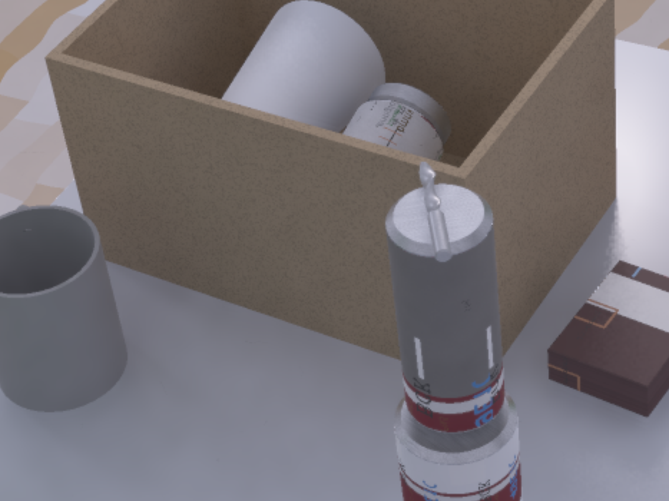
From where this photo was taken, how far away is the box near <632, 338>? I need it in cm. 124 centimetres
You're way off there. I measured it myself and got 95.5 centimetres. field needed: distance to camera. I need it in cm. 95.5 centimetres
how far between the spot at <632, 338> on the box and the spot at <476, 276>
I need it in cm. 21 centimetres
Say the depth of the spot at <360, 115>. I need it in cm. 100.4 centimetres
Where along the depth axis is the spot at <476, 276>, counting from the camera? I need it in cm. 76.7 centimetres
